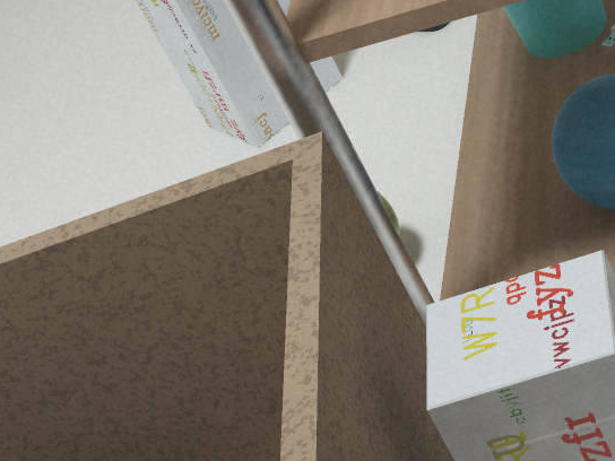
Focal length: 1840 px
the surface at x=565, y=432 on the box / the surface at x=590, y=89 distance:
24.5 centimetres
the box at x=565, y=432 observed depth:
68.6 centimetres
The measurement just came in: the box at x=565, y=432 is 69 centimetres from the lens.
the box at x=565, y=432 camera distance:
69 centimetres
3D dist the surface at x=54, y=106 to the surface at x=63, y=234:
50.1 centimetres
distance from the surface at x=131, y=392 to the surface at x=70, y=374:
2.9 centimetres
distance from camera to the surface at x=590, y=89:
88.6 centimetres
